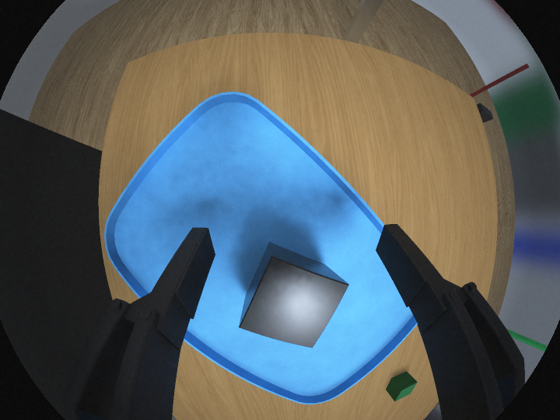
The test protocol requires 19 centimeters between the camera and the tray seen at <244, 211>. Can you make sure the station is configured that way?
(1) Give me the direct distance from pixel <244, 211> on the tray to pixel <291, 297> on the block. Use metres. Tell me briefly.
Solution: 0.073 m or so.
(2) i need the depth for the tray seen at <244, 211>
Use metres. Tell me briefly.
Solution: I'd say 0.139 m.
